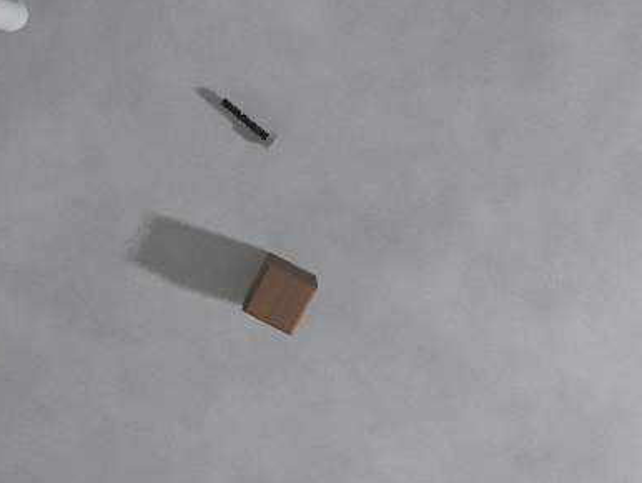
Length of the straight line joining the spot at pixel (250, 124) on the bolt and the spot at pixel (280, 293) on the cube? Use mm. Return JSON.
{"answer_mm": 68}
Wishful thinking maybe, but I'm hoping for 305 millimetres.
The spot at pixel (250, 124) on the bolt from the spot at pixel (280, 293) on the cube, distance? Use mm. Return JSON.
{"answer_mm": 68}
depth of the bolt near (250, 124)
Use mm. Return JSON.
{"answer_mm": 321}
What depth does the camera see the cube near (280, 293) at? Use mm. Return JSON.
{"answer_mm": 318}
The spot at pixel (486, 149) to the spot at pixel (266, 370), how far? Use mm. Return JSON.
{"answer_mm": 130}
